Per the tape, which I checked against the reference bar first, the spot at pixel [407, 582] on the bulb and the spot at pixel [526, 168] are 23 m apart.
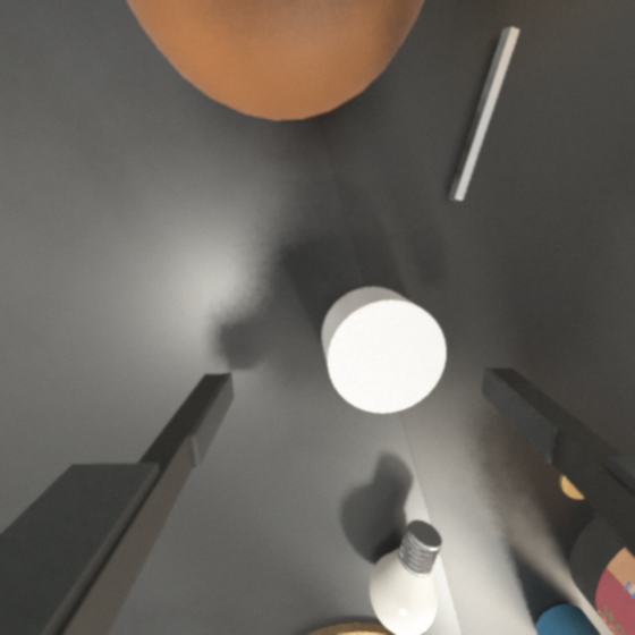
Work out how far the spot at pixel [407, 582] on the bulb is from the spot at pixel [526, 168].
About 0.158 m, going by the photo. Is 23 m a typo?
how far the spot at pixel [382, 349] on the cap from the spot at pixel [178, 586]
0.145 m
